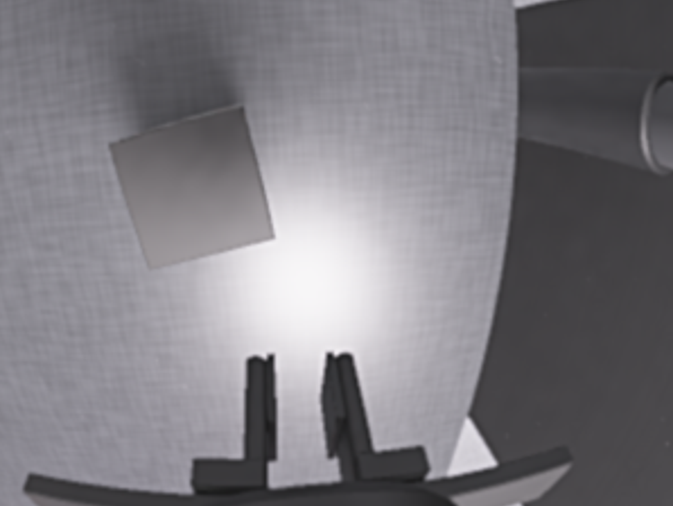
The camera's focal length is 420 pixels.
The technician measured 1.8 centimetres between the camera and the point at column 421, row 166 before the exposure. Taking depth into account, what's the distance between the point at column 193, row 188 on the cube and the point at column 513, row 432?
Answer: Roughly 81.6 centimetres in a straight line.
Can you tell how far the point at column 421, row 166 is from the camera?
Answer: 1.8 centimetres can't be right. It looks like about 26.3 centimetres.
